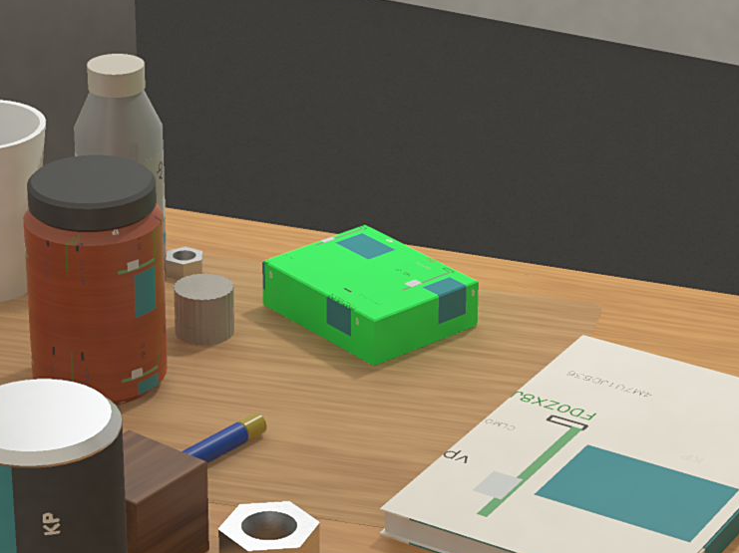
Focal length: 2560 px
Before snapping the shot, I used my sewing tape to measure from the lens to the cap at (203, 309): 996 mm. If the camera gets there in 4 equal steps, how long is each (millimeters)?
249 mm
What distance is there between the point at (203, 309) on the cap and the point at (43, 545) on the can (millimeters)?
255 mm
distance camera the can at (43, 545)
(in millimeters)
751 mm
